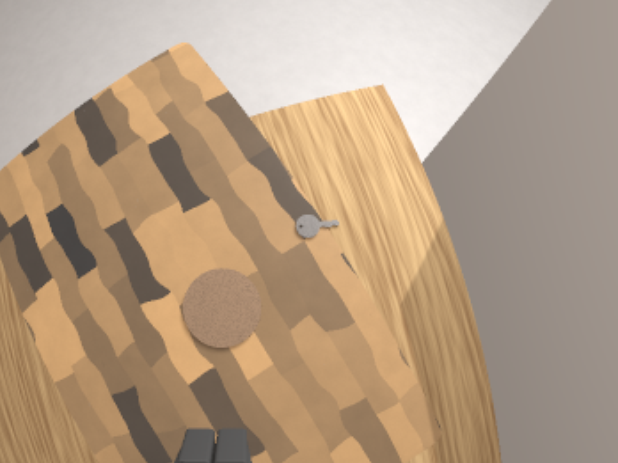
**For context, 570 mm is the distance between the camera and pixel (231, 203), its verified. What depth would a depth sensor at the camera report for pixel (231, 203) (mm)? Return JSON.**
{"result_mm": 570}

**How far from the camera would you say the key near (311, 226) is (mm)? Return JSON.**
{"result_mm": 565}

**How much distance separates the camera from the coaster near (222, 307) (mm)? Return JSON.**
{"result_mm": 527}

